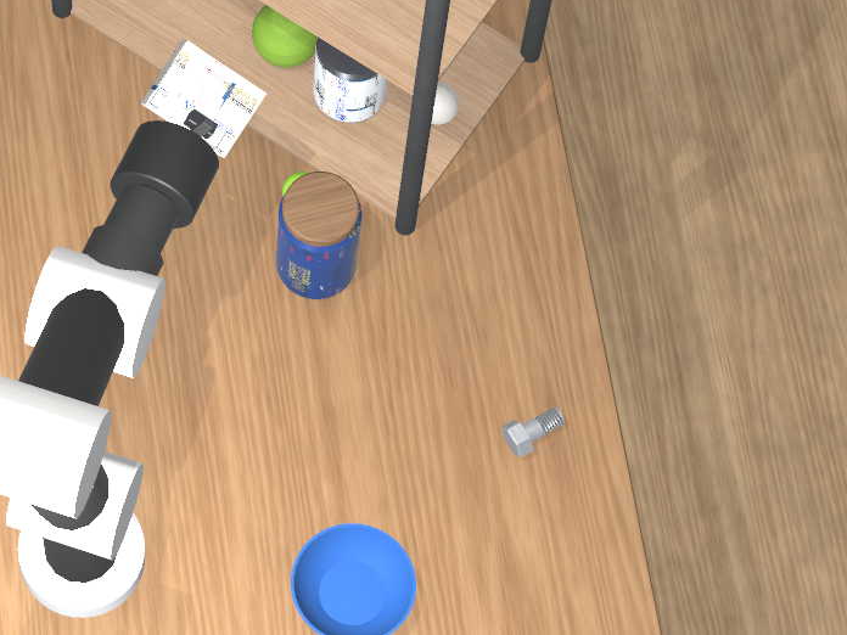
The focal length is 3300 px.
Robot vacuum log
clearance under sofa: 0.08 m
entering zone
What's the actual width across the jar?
About 0.08 m

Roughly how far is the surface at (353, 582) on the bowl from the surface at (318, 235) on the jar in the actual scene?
About 0.33 m

